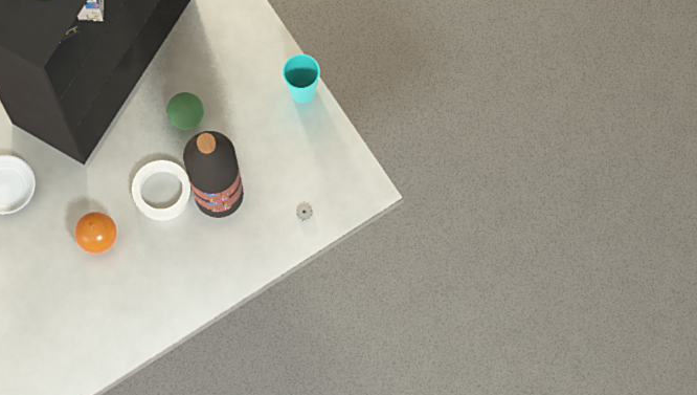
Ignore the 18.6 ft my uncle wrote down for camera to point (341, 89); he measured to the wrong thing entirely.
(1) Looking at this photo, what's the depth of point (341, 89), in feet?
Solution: 15.1 ft.
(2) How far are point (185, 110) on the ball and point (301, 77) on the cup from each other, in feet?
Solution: 0.7 ft.
